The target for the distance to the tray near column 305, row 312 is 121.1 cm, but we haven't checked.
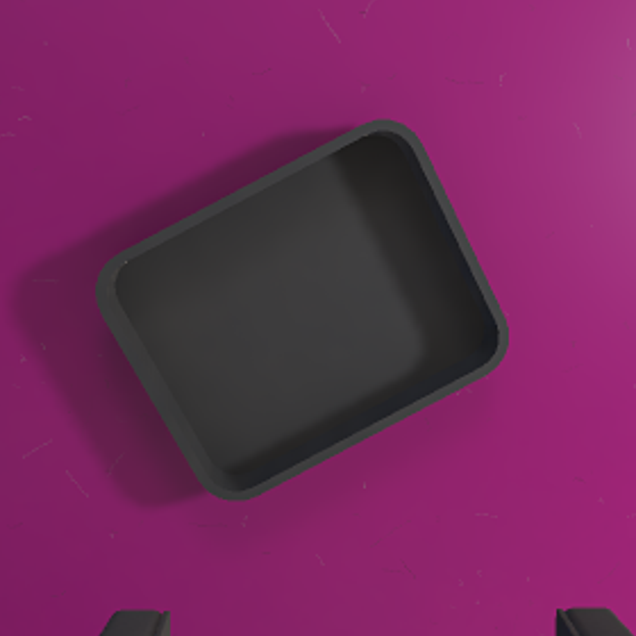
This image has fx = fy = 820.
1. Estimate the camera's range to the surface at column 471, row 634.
Approximately 38.7 cm.
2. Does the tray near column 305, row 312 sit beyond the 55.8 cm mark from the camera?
Nope.
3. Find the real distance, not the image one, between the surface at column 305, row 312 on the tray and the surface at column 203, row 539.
Approximately 11.4 cm.
